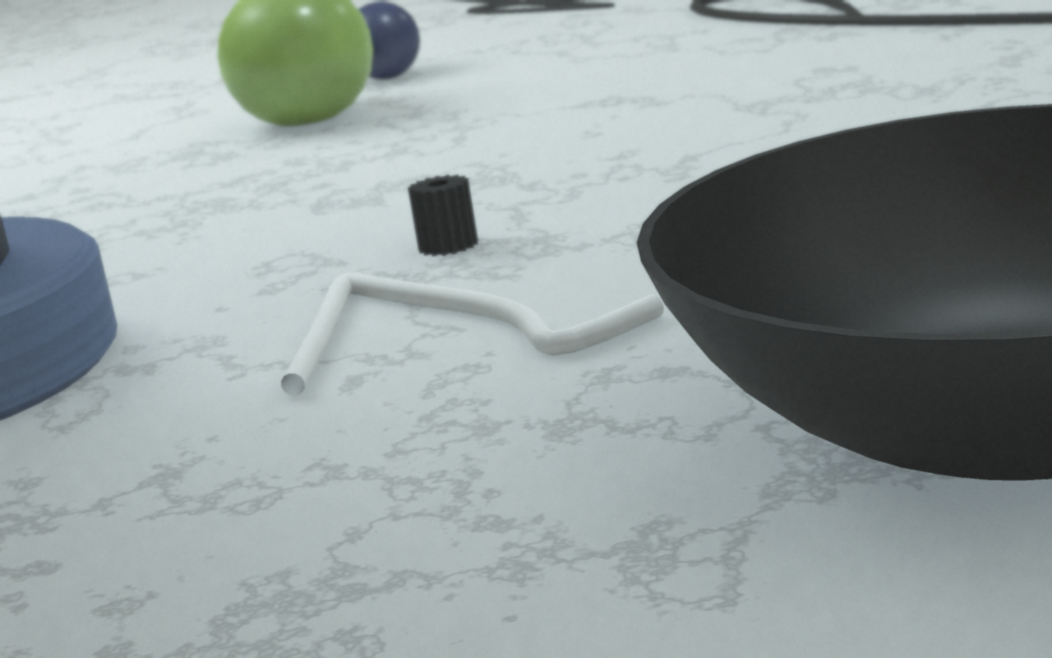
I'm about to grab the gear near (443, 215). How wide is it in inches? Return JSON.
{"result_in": 0.8}

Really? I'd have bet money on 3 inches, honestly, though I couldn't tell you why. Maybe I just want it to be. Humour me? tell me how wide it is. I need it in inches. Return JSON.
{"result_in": 0.8}

